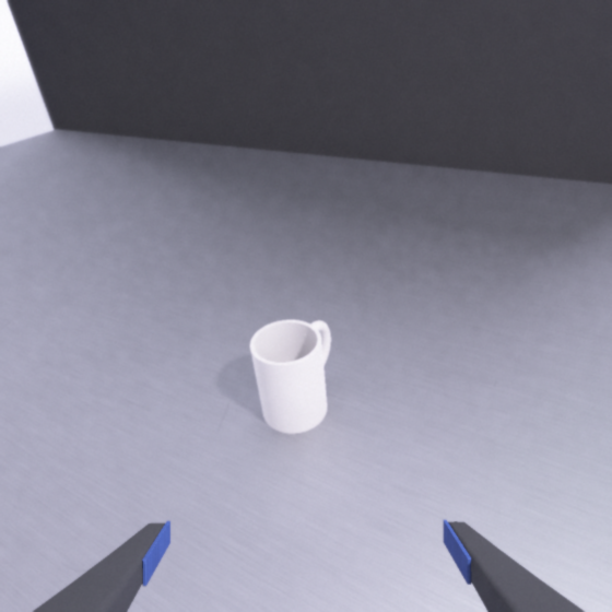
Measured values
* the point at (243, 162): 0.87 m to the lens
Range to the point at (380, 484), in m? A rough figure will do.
0.3

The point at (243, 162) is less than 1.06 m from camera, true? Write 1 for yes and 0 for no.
1

